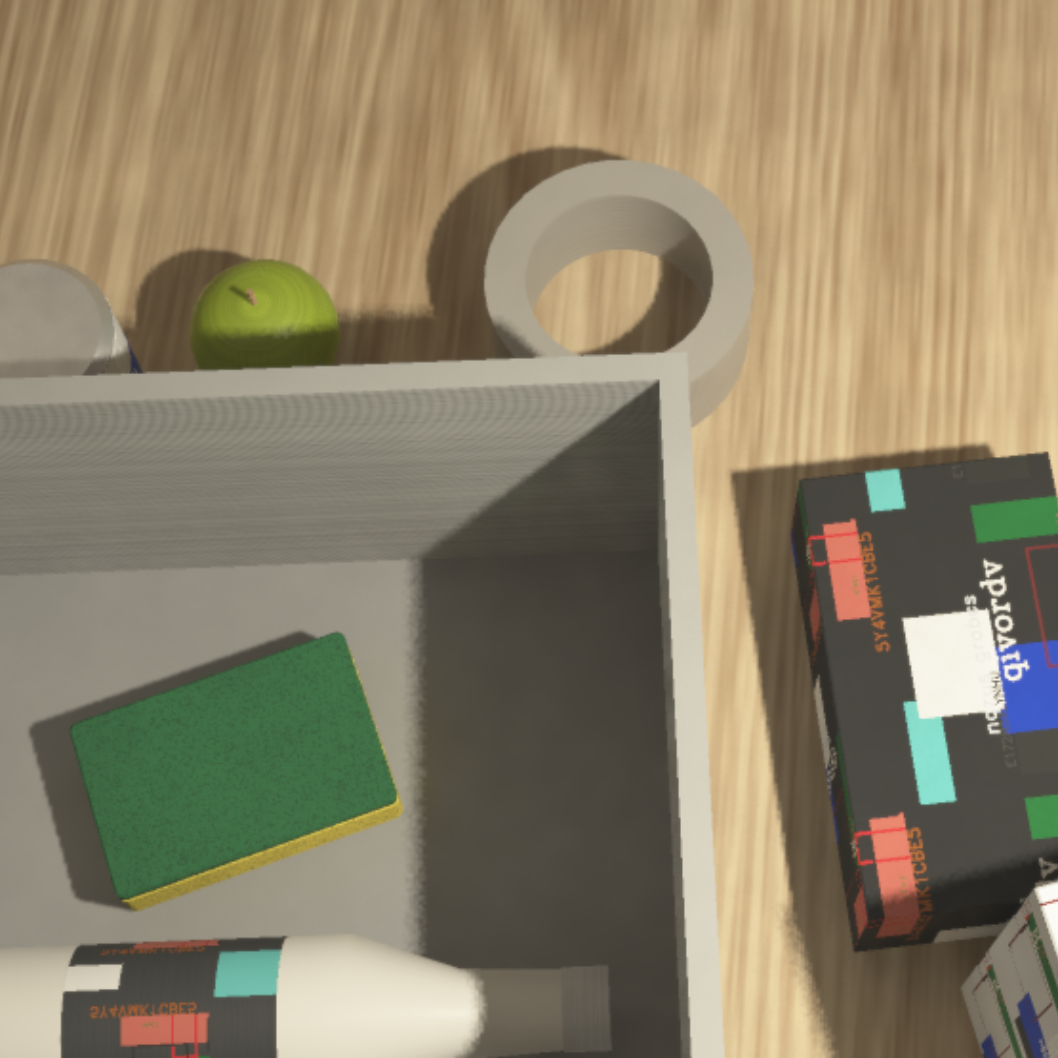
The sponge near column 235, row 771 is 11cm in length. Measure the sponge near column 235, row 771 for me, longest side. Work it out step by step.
Physical size = 11.0 cm (from the question)
So the length is 11.0 cm.
